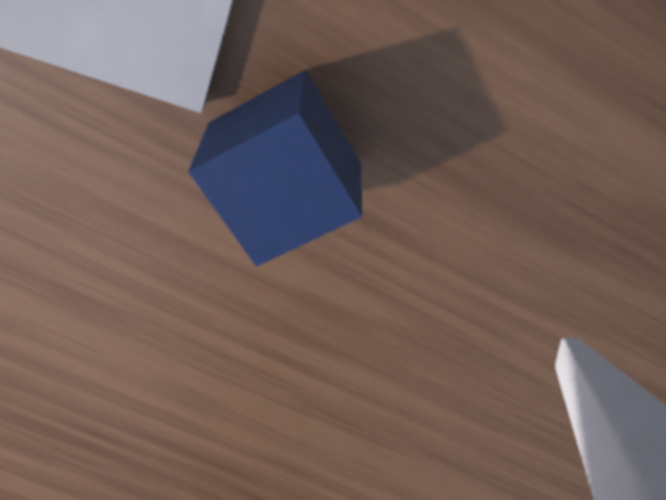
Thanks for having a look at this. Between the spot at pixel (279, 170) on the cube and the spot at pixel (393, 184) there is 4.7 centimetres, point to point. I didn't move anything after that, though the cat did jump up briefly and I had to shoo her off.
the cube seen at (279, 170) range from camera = 18.9 centimetres
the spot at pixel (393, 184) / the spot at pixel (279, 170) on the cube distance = 4.7 centimetres
